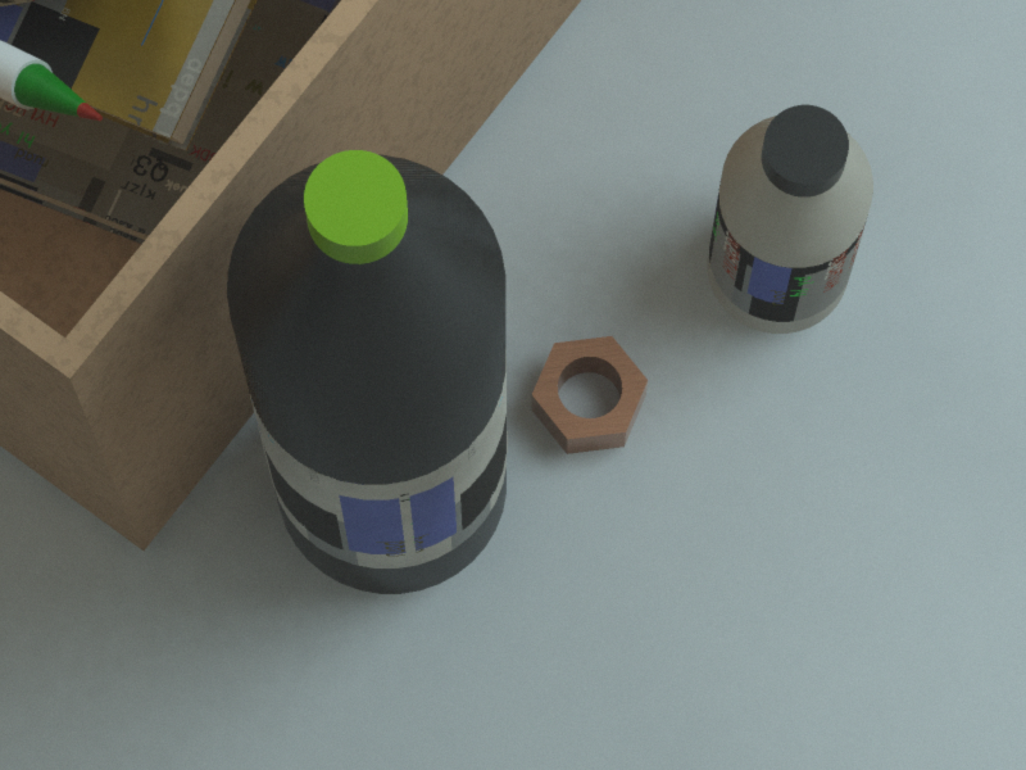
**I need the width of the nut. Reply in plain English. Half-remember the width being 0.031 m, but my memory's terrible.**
I'd say 0.039 m.

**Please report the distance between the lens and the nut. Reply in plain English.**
I'd say 1.271 m.

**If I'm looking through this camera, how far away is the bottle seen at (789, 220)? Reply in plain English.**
Roughly 1.192 m from the viewpoint.

